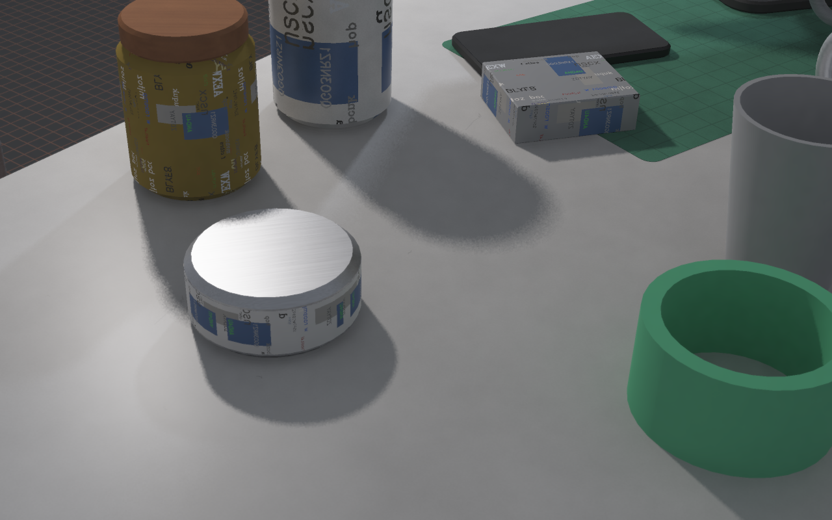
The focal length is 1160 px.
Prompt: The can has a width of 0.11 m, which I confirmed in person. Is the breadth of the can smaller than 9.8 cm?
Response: no

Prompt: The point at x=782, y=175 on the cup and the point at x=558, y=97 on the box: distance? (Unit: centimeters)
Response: 27.4 cm

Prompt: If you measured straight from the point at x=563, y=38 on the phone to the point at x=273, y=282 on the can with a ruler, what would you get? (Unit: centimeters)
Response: I get 52.7 cm.

